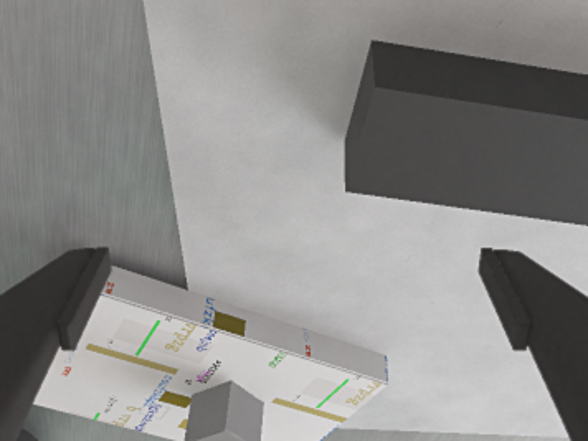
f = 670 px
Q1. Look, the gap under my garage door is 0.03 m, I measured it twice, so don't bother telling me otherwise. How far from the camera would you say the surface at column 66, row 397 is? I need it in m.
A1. 0.379 m

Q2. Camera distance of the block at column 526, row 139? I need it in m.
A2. 0.218 m

